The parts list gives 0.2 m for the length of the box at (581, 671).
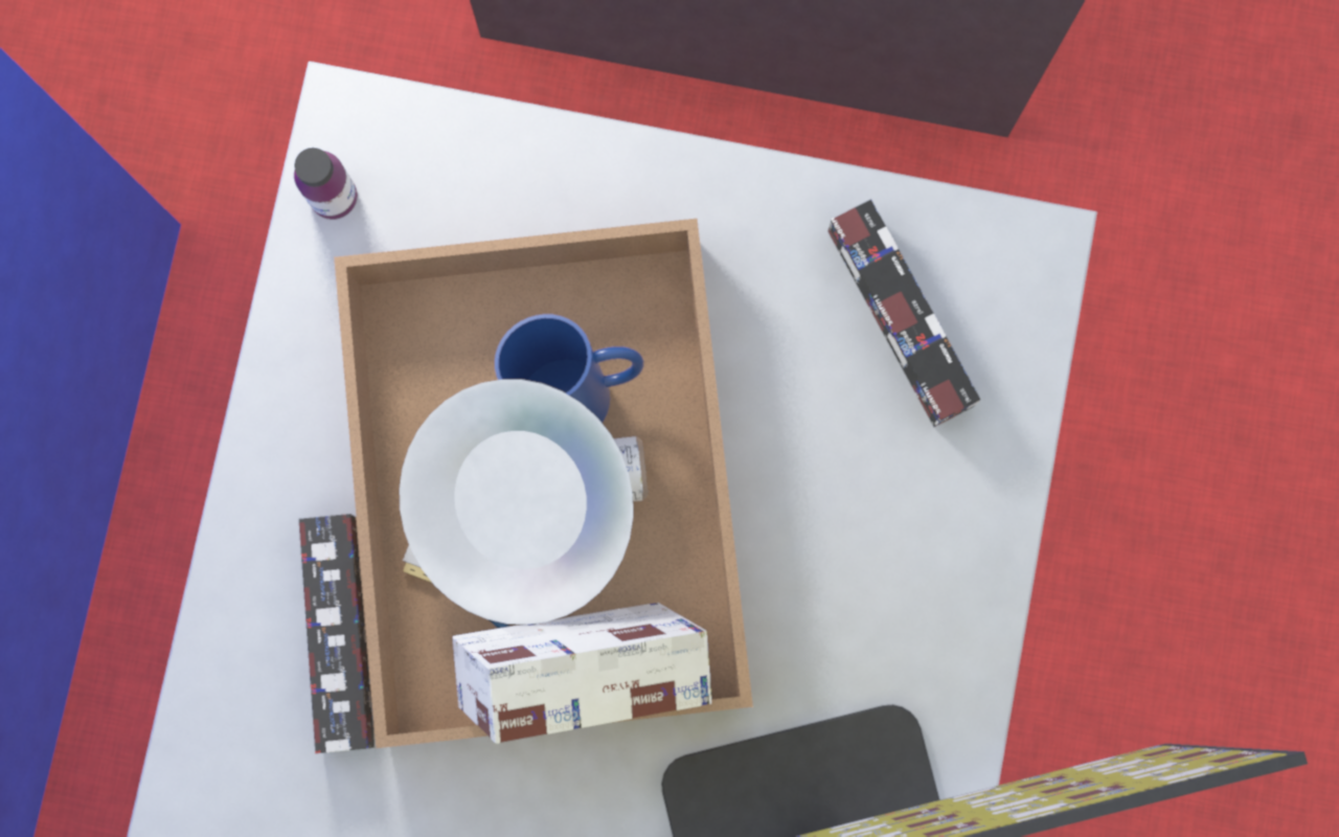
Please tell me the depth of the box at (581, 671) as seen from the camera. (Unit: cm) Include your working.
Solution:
True size = 20.0 cm (from the question)
Opposite edges: (457, 692), (707, 651)
Apparent size = sqrt((707 - 457)^2 + (692 - 651)^2) = 253 px
Focal length ≈ 1990 px
Distance = focal length * true size / apparent size = 1990 * 20.0 / 253 = 157.3 cm
